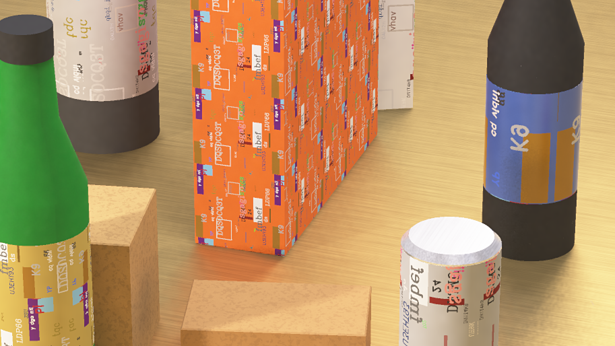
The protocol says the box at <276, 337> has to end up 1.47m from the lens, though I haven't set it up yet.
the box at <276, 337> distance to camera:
1.4m.
